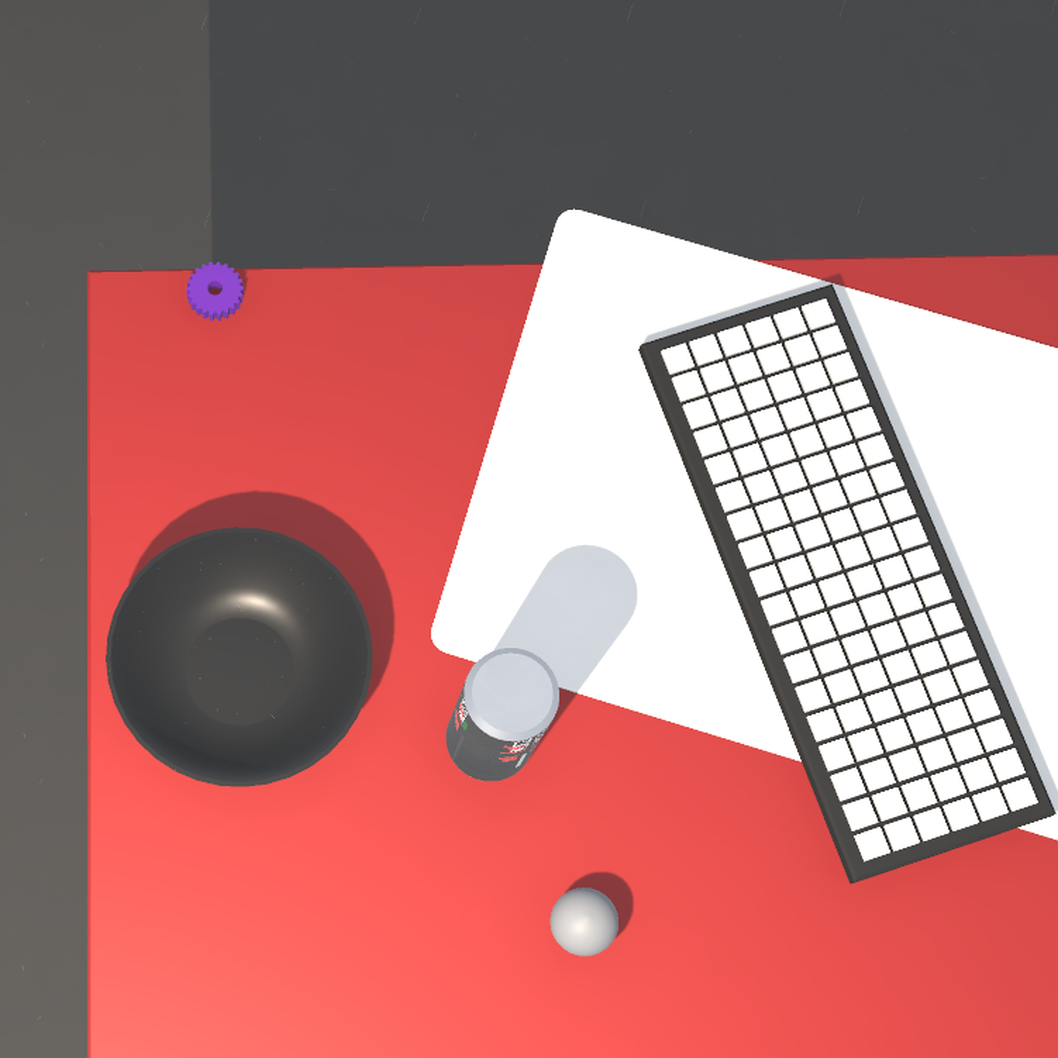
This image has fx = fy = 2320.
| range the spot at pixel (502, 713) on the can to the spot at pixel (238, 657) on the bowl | 0.21 meters |
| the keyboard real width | 0.13 meters |
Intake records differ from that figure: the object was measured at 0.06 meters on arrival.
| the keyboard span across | 0.06 meters |
